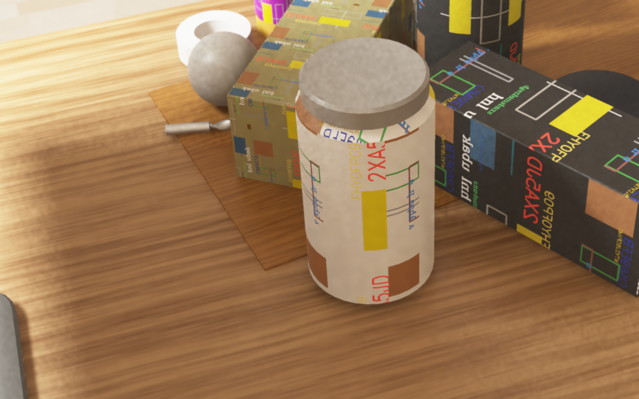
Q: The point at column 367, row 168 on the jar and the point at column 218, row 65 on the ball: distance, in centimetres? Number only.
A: 24.6
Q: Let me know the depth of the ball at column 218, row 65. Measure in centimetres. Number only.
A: 90.8
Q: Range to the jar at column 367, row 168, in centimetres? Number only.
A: 69.9
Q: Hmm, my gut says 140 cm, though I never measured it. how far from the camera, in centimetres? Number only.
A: 69.9
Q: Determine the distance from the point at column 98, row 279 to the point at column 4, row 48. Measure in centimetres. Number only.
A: 30.7
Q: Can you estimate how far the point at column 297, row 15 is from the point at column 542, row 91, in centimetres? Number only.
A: 19.9
